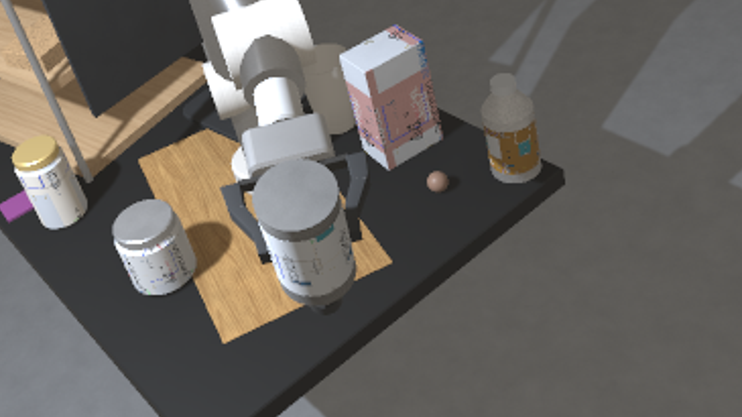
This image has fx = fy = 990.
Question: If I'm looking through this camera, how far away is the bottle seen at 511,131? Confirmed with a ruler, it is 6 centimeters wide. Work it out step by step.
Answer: Real size ~ 6.0 cm (as stated)
Endpoints: (484, 131), (534, 124)
Size in the image = sqrt((534 - 484)**2 + (131 - 124)**2) = 50 px
Depth = focal length * real size / size in the image = 990 * 6.0 / 50 = 118.8 cm
